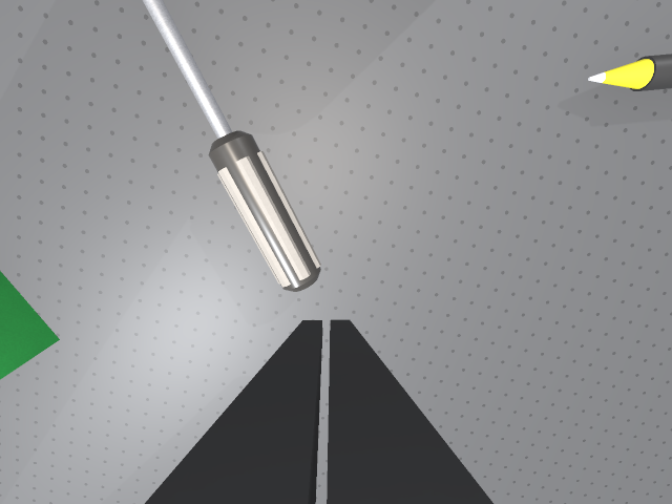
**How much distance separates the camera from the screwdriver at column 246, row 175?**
12 centimetres or so.

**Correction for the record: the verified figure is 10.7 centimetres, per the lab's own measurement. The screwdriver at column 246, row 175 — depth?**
The depth is 10.7 centimetres.

